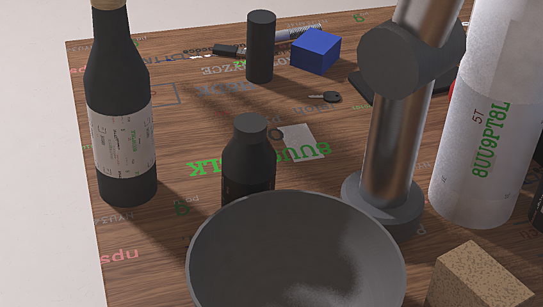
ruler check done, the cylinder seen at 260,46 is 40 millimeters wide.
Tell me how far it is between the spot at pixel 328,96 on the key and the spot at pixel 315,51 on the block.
80 millimeters
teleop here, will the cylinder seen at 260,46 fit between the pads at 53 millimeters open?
yep
